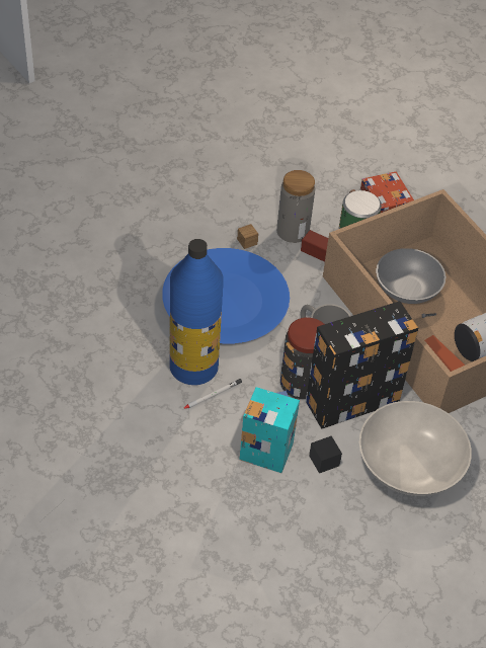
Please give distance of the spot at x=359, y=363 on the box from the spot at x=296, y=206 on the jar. 0.43 metres
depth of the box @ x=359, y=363 1.98 metres
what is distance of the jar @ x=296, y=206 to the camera 2.29 metres
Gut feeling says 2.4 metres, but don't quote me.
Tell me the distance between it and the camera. 2.29 metres
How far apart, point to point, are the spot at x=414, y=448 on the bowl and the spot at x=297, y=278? 0.43 metres
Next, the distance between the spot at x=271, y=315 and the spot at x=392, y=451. 0.35 metres
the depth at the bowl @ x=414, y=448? 2.07 metres
